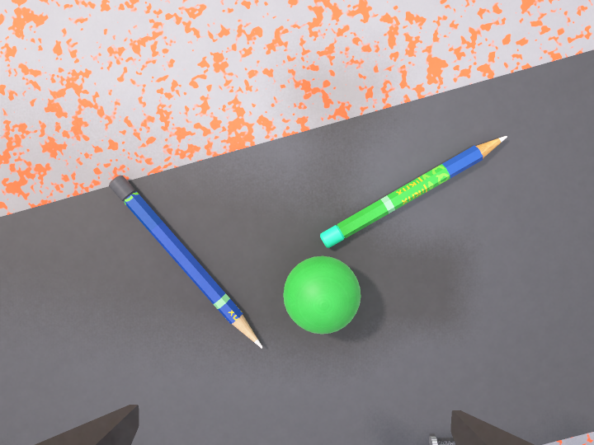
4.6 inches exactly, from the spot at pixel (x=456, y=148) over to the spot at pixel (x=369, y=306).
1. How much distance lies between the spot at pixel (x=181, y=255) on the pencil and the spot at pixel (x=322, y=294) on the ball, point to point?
In the real scene, the spot at pixel (x=181, y=255) on the pencil and the spot at pixel (x=322, y=294) on the ball are separated by 3.8 inches, point to point.
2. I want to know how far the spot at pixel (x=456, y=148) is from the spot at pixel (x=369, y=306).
Straight-line distance, the spot at pixel (x=456, y=148) to the spot at pixel (x=369, y=306): 4.6 inches.
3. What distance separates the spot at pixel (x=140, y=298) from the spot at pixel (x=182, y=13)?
A string stretched from the spot at pixel (x=140, y=298) to the spot at pixel (x=182, y=13) would measure 7.3 inches.
